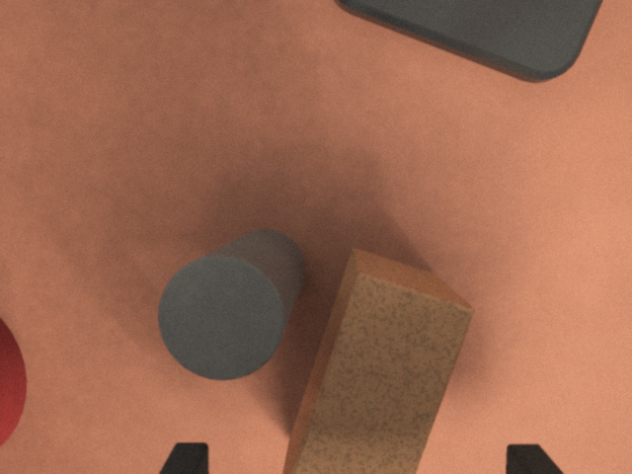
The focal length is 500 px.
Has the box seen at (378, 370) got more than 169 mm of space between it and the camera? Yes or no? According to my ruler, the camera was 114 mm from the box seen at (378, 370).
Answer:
No.
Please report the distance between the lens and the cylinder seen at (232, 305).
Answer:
The depth is 98 mm.
